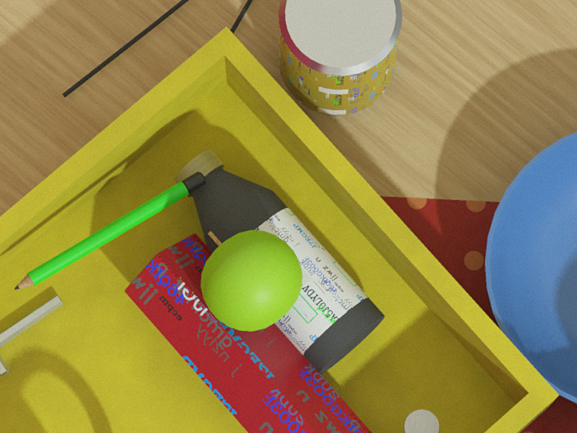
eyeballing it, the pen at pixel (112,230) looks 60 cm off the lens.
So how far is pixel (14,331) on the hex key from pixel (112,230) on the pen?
Roughly 10 cm
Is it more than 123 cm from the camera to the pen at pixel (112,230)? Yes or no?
Yes
